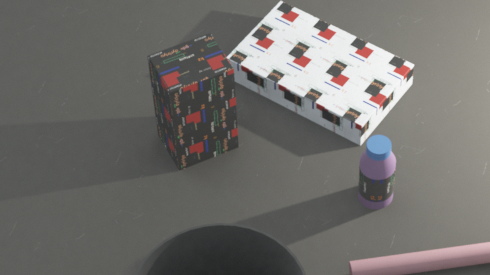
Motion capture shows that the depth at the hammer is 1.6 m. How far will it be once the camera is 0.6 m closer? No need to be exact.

1 m

